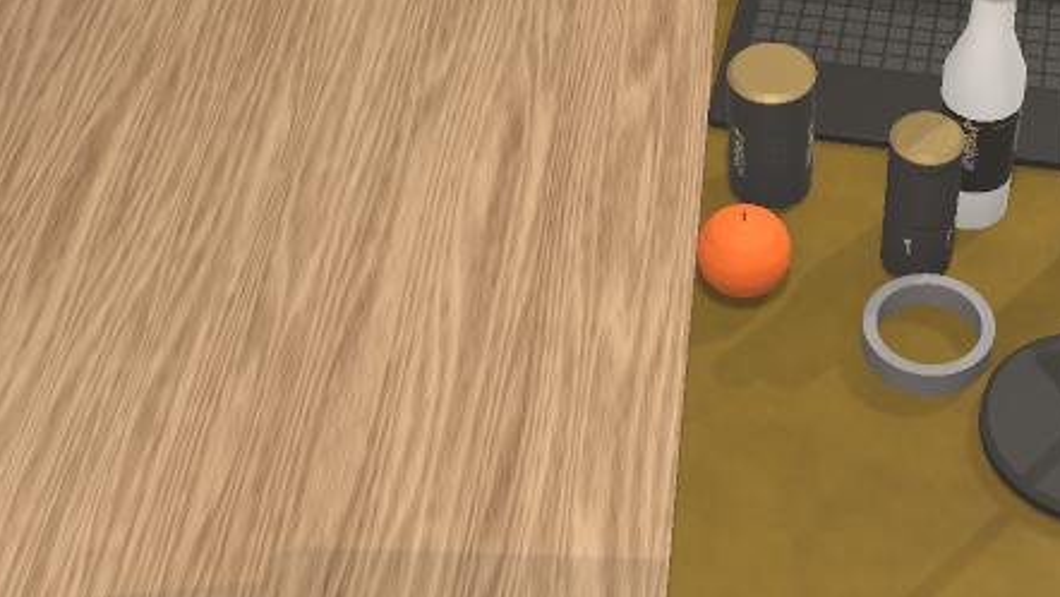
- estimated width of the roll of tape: 0.09 m
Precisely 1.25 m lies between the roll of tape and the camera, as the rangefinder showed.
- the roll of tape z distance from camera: 1.25 m
